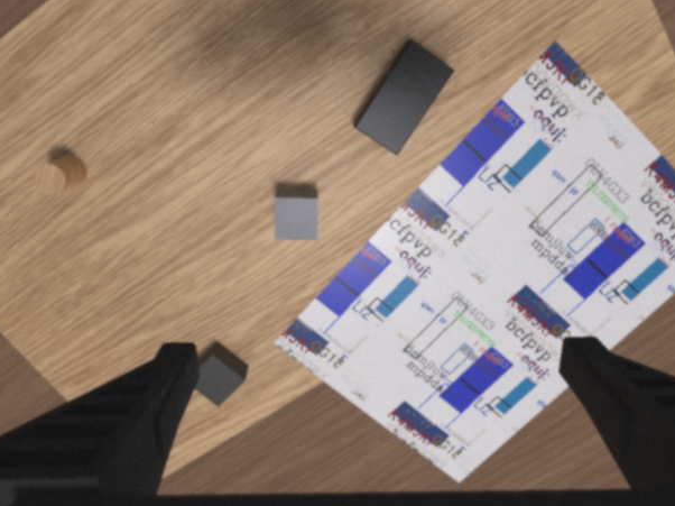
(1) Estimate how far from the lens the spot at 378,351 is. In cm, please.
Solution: ~43.8 centimeters
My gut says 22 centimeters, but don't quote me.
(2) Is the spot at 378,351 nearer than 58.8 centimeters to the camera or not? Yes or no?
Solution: yes
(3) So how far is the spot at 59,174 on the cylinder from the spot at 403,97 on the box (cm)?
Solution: ~22.6 centimeters
